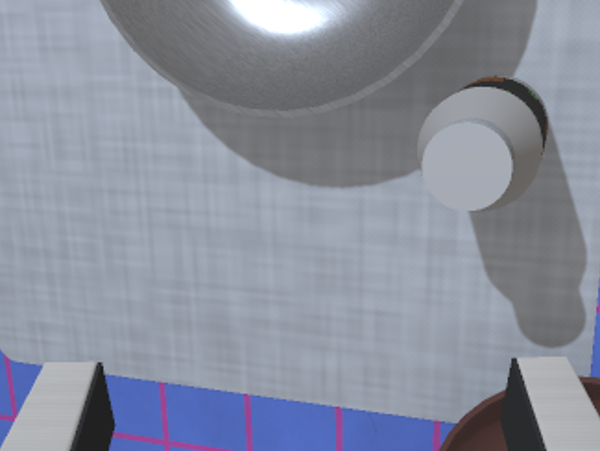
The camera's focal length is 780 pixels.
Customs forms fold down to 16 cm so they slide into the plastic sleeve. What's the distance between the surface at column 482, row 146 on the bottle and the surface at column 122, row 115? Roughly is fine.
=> ~23 cm.
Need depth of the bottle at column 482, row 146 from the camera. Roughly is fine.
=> ~26 cm.
